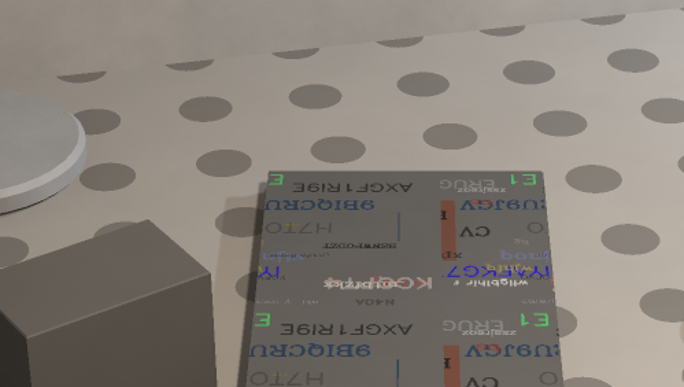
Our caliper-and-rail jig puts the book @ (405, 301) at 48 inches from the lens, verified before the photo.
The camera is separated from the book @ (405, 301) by 48 inches.
